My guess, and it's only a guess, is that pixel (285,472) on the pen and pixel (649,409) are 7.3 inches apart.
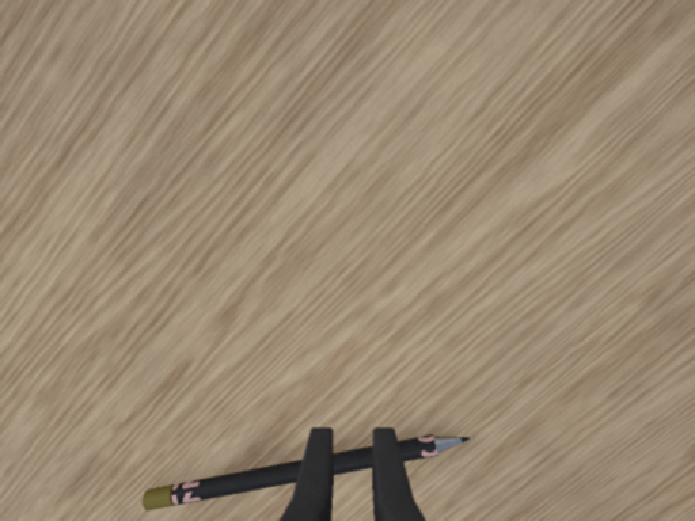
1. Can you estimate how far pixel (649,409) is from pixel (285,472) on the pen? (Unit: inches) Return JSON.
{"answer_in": 5.9}
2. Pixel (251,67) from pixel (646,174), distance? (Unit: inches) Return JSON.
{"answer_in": 5.4}
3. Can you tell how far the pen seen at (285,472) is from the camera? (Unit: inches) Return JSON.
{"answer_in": 7.1}
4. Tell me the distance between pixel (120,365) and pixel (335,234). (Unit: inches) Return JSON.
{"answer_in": 3.9}
